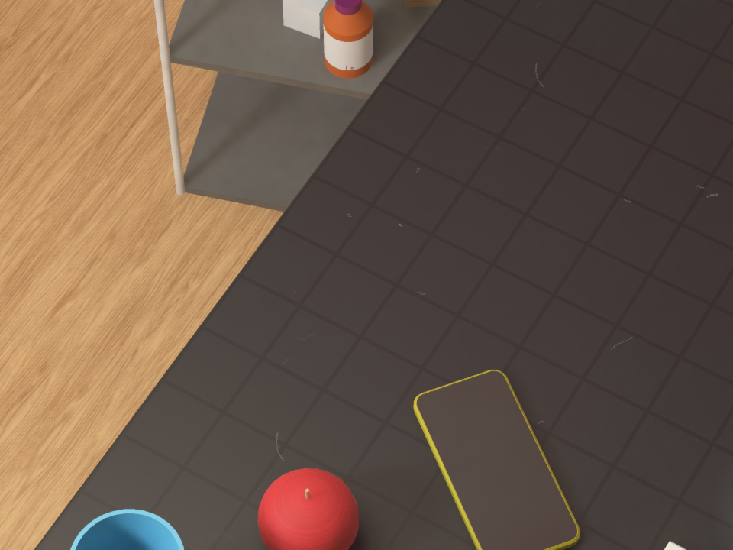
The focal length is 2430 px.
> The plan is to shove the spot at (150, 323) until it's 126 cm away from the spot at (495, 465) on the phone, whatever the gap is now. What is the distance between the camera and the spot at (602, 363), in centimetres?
The spot at (602, 363) has a depth from the camera of 176 cm.
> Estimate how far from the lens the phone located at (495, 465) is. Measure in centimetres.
The distance between the lens and the phone located at (495, 465) is 171 cm.
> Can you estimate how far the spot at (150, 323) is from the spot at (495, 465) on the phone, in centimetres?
A string stretched from the spot at (495, 465) on the phone to the spot at (150, 323) would measure 119 cm.
